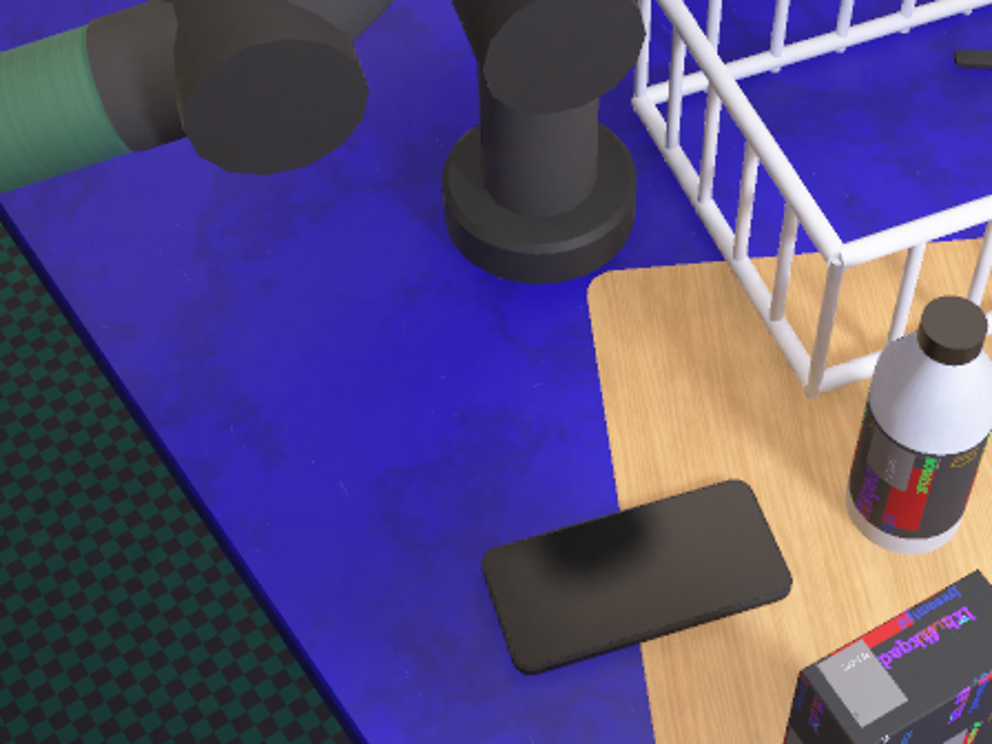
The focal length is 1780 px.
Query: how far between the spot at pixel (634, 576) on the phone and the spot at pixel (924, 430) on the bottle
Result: Between the spot at pixel (634, 576) on the phone and the spot at pixel (924, 430) on the bottle, the distance is 16.7 cm.
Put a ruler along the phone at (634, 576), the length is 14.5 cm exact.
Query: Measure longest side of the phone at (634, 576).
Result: The overall length of the phone at (634, 576) works out to 14.5 cm.
